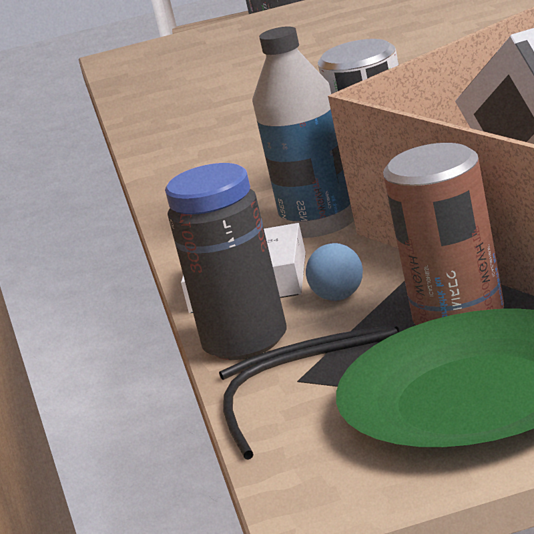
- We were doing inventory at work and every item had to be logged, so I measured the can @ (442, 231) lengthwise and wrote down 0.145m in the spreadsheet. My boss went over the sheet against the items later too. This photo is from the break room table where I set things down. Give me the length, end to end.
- 0.145m
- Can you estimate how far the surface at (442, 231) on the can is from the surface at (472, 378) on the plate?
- 0.127m
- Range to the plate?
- 1.412m
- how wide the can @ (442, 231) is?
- 0.08m
